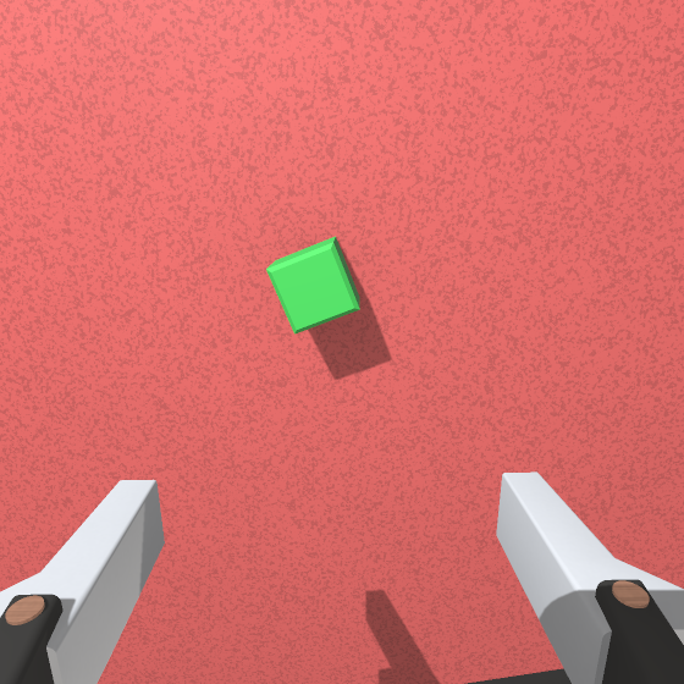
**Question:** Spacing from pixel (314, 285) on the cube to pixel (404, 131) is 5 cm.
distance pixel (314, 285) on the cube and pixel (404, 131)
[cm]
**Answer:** 5 cm

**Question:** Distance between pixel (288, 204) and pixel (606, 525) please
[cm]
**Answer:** 15 cm

